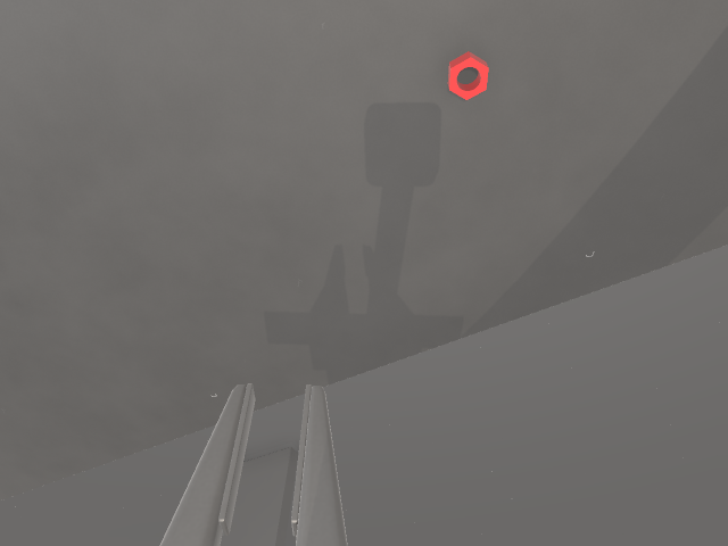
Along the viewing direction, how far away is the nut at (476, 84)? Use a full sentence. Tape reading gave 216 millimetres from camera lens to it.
The z-distance from the camera to the nut at (476, 84) is 216 millimetres.
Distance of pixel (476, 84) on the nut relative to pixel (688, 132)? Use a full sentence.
The Euclidean distance from pixel (476, 84) on the nut to pixel (688, 132) measures 93 millimetres.
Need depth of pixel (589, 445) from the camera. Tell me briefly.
Along the camera's viewing axis, pixel (589, 445) is 1287 millimetres out.
